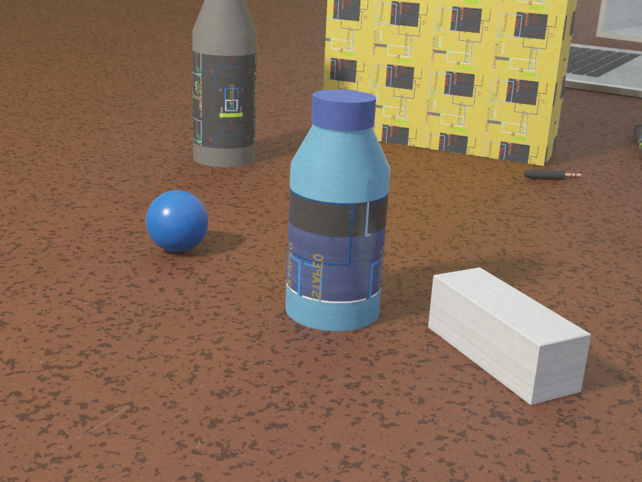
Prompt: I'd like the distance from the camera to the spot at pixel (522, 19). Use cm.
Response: 69 cm.

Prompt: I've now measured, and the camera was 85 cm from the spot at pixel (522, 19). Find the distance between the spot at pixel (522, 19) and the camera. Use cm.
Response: 85 cm from the camera.

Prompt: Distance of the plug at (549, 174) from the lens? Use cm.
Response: The depth is 83.8 cm.

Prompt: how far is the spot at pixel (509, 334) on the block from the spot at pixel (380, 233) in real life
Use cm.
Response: It comes to 10 cm.

